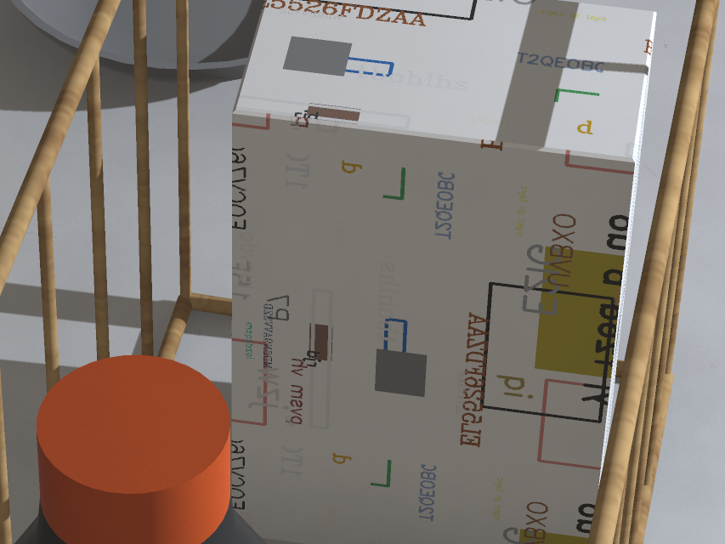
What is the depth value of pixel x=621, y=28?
83 cm
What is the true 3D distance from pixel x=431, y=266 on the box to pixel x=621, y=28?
7.7 cm
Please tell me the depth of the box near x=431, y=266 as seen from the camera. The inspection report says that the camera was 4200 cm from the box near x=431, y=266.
I think there's been a mix-up: it looks like 82.7 cm, not 4200 cm.
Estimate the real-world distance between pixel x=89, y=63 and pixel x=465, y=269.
11.3 cm
